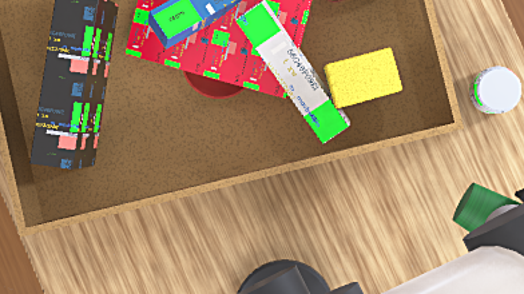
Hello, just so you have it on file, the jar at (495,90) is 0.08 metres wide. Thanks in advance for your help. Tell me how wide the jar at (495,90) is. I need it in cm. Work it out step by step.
Actual span ≈ 8.0 cm (given)
Answer: 8.0 cm
